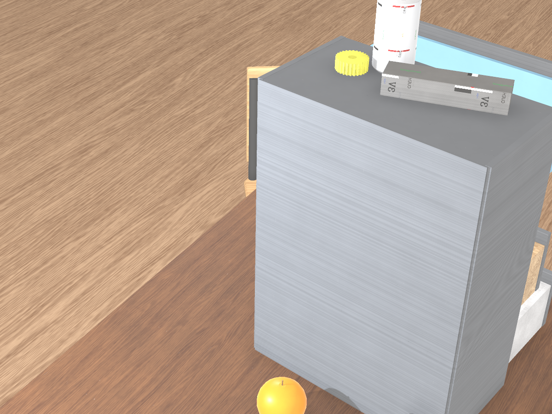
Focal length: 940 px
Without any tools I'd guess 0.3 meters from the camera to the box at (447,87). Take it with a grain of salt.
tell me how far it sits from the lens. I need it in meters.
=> 1.4 meters
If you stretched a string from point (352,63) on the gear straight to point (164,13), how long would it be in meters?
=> 4.1 meters
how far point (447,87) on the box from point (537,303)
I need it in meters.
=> 0.5 meters
